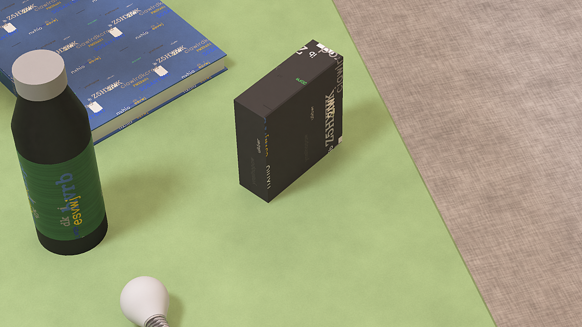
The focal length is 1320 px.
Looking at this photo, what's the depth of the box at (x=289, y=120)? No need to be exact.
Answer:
33 inches
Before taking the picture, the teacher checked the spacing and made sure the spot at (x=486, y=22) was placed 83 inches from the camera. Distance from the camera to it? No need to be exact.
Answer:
83 inches
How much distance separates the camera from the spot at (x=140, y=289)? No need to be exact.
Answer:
31 inches
